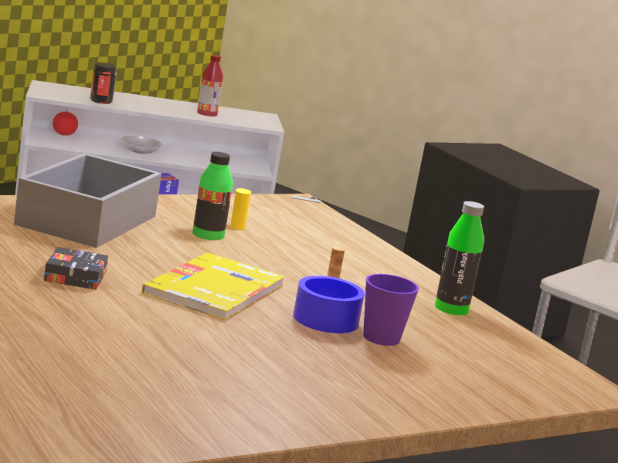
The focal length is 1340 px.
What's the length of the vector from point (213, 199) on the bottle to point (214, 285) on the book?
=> about 0.25 meters
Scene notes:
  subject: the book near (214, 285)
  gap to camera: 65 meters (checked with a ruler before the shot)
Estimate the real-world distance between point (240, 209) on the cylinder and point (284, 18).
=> about 3.82 meters
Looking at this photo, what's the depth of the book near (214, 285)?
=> About 1.89 meters, going by the photo. Is 65 meters a typo?
